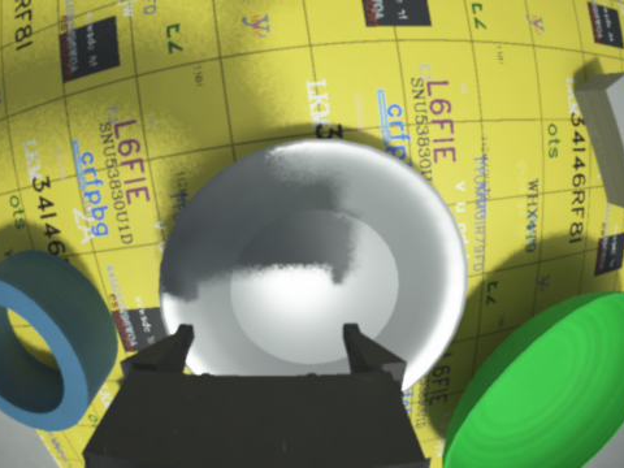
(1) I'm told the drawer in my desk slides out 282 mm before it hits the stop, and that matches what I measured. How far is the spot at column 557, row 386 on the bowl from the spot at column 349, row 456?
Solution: 269 mm.
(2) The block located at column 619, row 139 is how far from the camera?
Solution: 168 mm.
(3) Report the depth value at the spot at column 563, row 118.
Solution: 191 mm.
